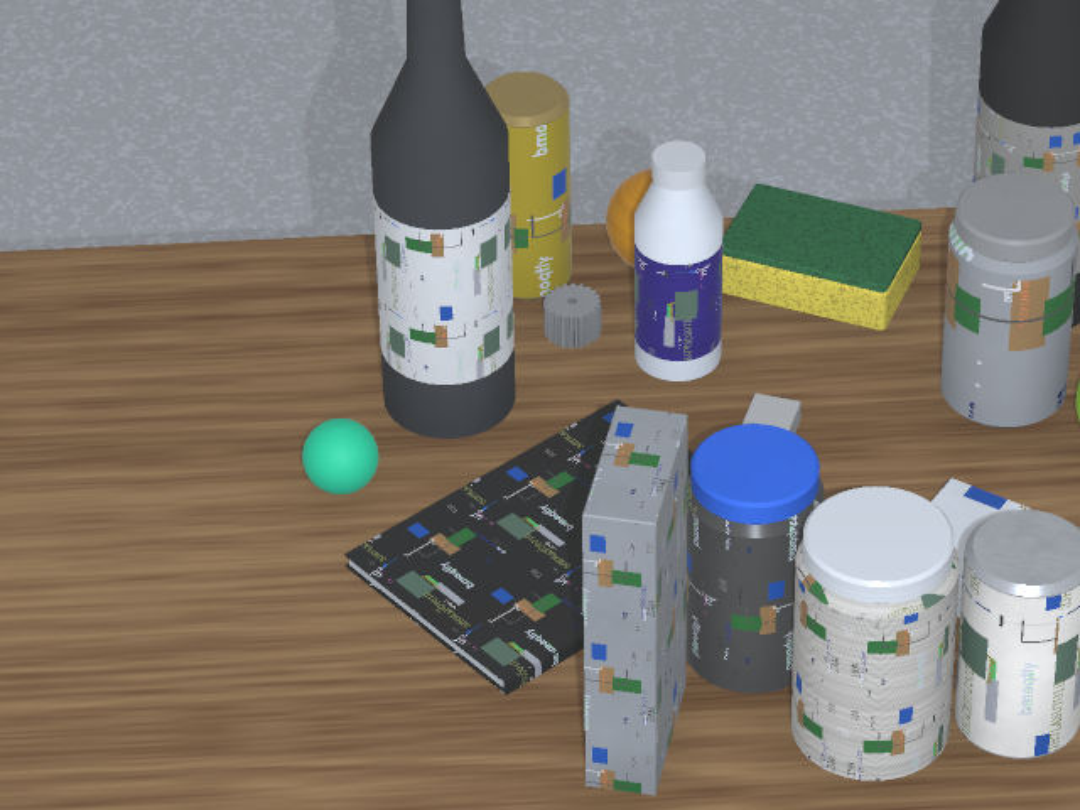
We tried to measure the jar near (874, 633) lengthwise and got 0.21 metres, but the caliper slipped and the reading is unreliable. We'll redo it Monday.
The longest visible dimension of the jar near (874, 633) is 0.15 metres.
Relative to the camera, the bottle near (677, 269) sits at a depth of 2.43 metres.
